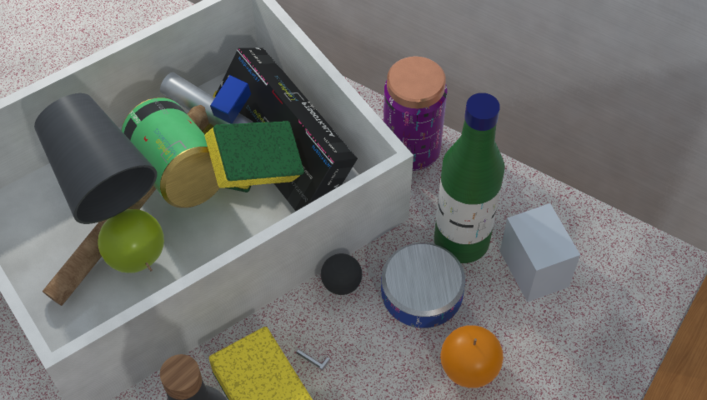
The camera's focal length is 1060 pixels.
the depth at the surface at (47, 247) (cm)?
113.1 centimeters, roughly.
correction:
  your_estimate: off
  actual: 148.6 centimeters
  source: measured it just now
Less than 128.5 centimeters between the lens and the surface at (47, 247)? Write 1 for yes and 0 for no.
0
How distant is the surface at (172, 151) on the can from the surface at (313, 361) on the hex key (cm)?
I get 33.2 centimeters.
